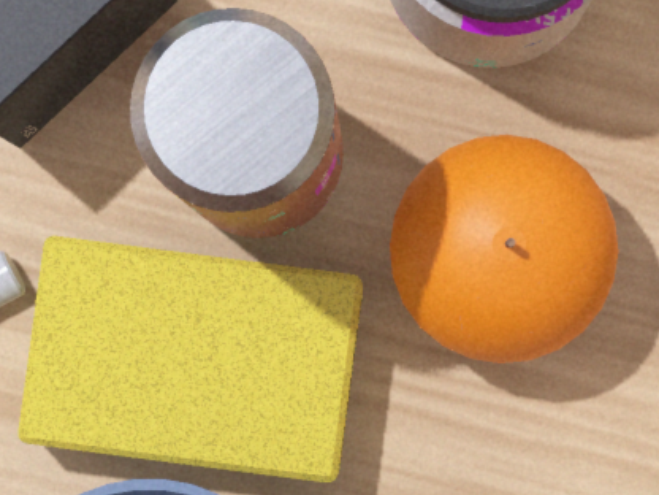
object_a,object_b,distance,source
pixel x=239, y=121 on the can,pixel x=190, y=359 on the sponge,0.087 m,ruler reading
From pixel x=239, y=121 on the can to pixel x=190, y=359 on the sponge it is 0.087 m.
